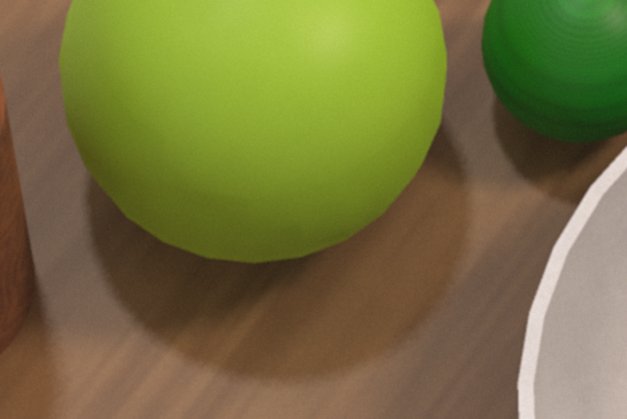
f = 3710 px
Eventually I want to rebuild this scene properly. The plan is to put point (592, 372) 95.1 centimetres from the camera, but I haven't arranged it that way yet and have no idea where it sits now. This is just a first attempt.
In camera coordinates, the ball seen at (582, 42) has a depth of 77.2 centimetres.
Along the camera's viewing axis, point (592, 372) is 75.5 centimetres out.
